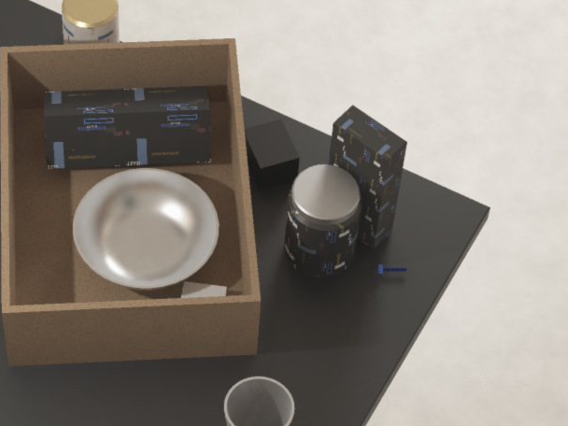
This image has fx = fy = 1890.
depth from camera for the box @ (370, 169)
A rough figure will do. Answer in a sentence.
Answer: Measured from the camera, the box @ (370, 169) is 2.3 m away.
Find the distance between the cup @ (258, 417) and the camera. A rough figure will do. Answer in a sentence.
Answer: The distance from the camera to the cup @ (258, 417) is 2.2 m.
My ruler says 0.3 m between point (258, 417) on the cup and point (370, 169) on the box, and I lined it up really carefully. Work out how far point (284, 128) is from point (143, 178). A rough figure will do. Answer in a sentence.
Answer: Point (284, 128) and point (143, 178) are 0.2 m apart.
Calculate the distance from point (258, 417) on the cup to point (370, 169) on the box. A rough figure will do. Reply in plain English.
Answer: Straight-line distance, point (258, 417) on the cup to point (370, 169) on the box: 0.3 m.
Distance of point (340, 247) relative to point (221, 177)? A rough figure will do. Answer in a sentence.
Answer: In the real scene, point (221, 177) and point (340, 247) are separated by 0.2 m, point to point.
